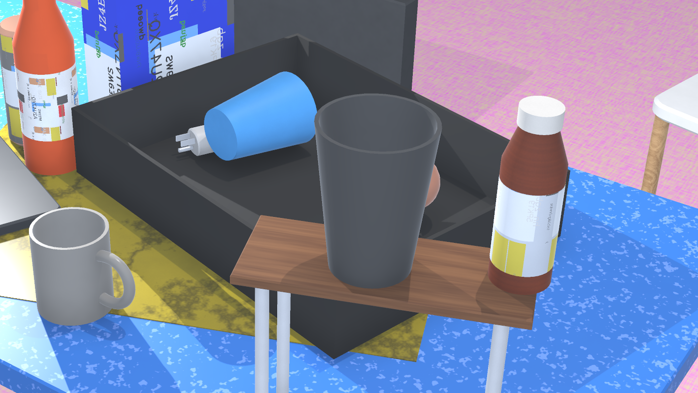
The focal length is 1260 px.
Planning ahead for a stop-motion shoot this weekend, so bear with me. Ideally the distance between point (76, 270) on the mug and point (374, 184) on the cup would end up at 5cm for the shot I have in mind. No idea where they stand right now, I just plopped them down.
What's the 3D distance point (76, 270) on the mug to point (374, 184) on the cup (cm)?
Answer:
Approx. 36cm
